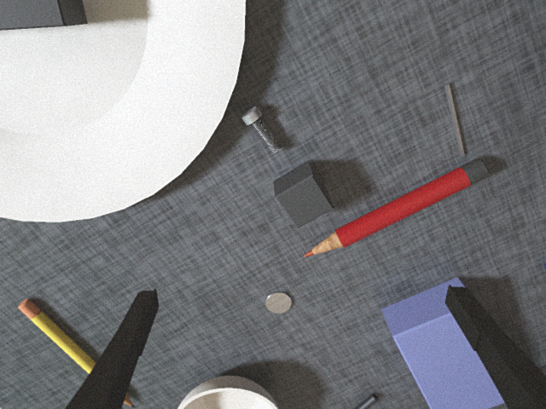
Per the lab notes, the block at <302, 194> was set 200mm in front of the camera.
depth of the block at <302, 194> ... 200mm
